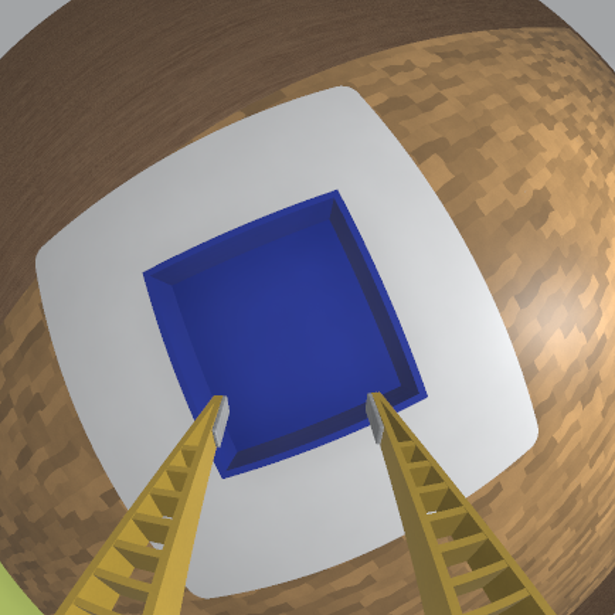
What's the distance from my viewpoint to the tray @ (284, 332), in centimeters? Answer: 21.1 centimeters
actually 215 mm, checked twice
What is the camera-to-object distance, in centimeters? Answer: 21.5 centimeters
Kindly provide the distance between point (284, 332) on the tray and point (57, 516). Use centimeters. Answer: 33.7 centimeters
